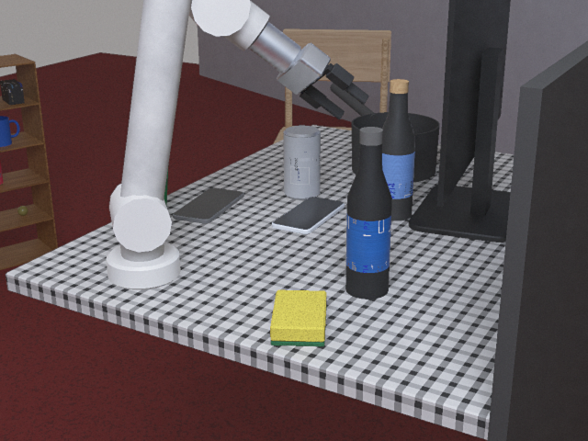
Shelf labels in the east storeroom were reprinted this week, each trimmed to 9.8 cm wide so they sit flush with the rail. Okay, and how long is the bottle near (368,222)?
23.6 cm.
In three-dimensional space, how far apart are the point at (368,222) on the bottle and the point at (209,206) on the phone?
43.4 cm.
